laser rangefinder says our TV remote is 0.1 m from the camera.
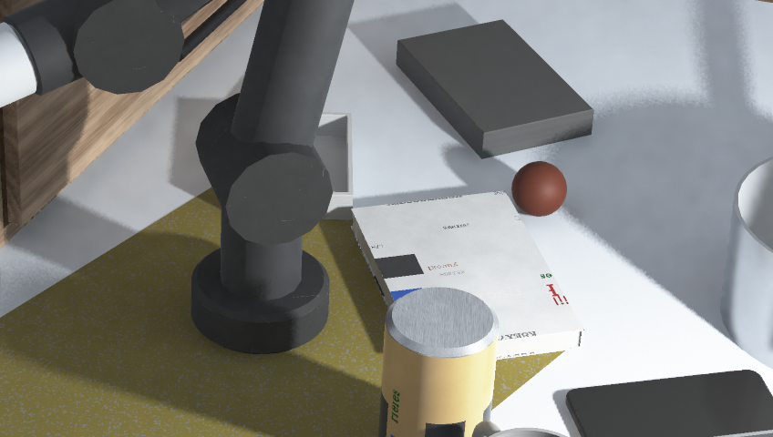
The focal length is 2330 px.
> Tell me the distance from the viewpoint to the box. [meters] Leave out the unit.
1.91
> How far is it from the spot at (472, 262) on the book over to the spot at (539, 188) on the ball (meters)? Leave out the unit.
0.1
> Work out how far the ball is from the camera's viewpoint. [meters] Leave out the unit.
1.78
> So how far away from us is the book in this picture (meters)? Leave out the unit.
1.72
